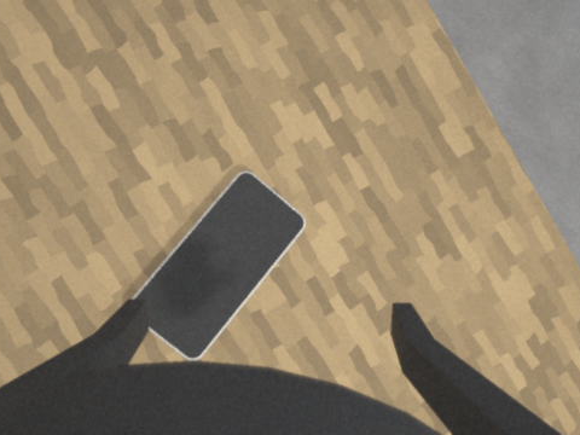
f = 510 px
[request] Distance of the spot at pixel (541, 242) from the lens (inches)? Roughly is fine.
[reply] 18 in.
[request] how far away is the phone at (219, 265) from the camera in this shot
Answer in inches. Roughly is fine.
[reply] 16 in.
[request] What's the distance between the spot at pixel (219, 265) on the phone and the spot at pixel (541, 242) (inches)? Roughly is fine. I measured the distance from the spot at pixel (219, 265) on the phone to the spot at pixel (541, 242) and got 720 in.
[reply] It looks closer to 12 in, so I'd double-check that 720 in.
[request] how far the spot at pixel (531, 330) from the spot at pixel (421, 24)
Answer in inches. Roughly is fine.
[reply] 12 in.
